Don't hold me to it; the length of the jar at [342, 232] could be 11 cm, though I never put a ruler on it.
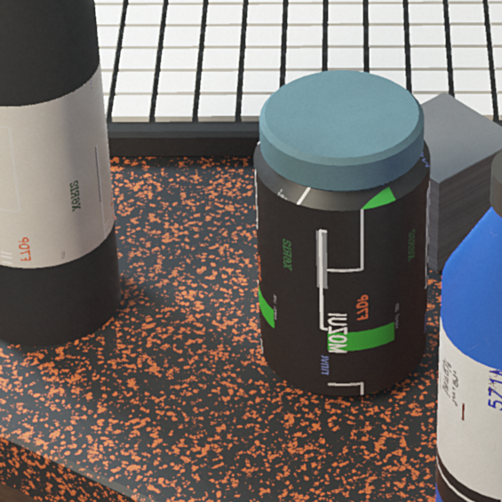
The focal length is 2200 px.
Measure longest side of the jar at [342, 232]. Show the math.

Depth ≈ 82.8 cm
Edges: (342, 70), (342, 396)
Size in pixels = 396 - 70 = 326 px
True size = depth * size in pixels / focal length = 82.8 * 326 / 2200 = 12.3 cm
